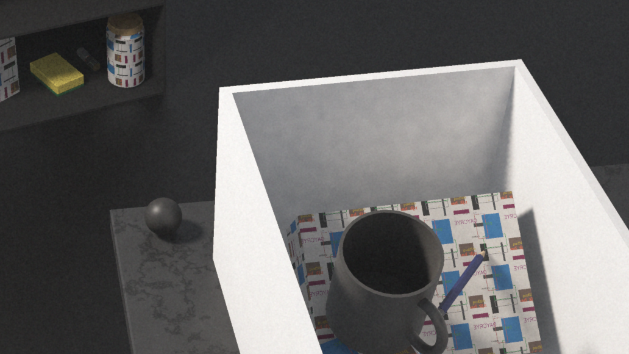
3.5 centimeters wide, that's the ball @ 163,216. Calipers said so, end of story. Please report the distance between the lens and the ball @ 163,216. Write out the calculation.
True span = 3.5 cm (given)
Endpoints: (144, 216), (181, 216)
Span in pixels = 181 - 144 = 37 px
Focal length ≈ 1300 px
Depth = focal length · true span / span in pixels = 1300 · 3.5 / 37 = 123.0 cm
